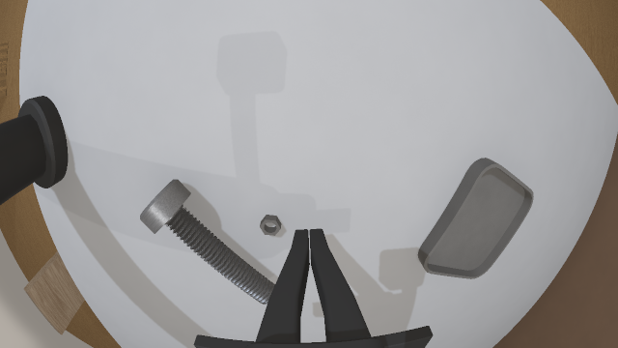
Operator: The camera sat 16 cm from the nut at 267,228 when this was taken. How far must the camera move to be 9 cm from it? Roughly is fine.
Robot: That would be 7 cm.
